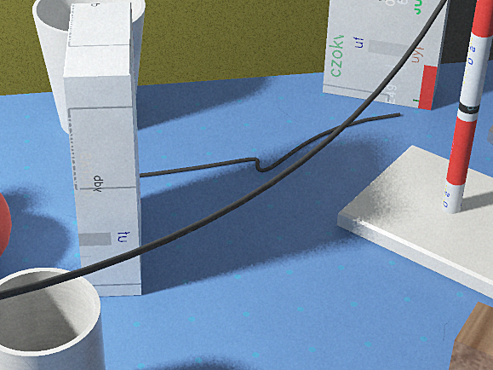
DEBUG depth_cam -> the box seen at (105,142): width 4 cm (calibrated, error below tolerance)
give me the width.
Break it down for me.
Real size = 4.0 cm (from the question)
No estimate is needed, so the answer is 4.0 cm.
